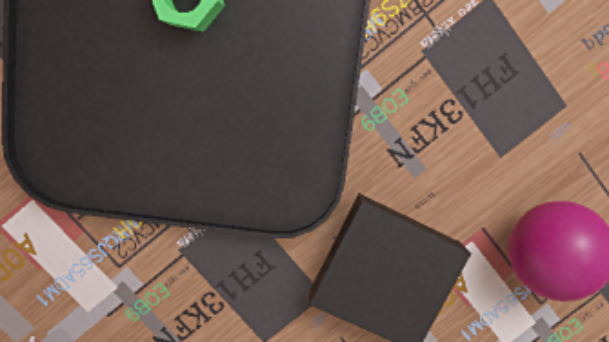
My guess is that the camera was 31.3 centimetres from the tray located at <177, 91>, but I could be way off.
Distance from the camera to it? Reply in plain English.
Around 29.3 centimetres.
